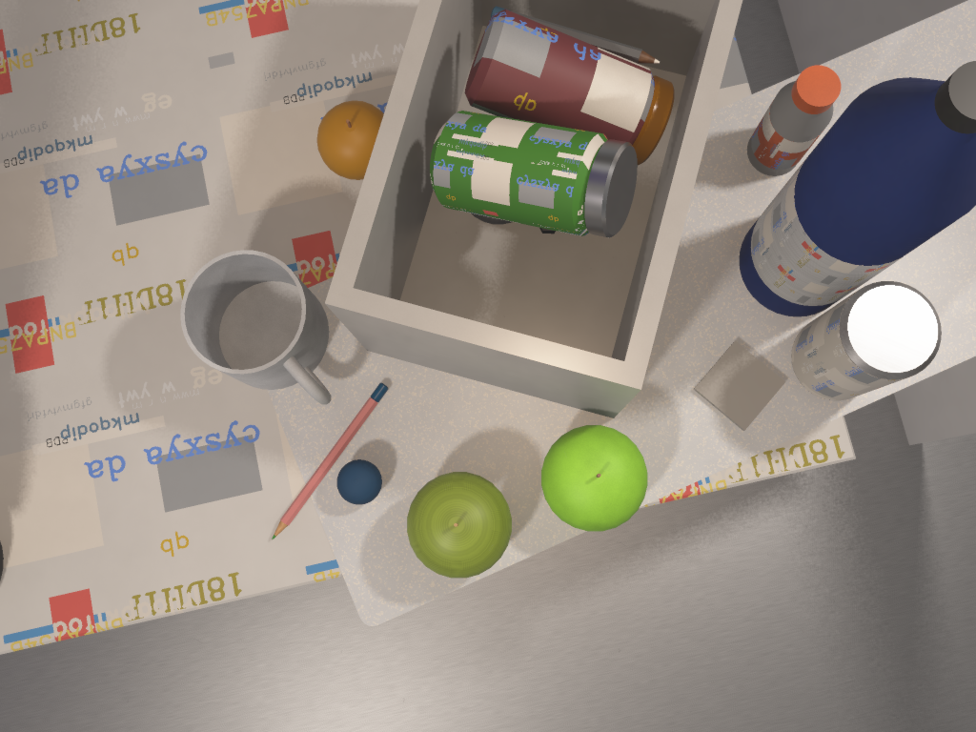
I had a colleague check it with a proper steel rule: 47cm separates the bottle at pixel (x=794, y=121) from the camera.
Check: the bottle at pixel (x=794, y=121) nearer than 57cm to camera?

yes

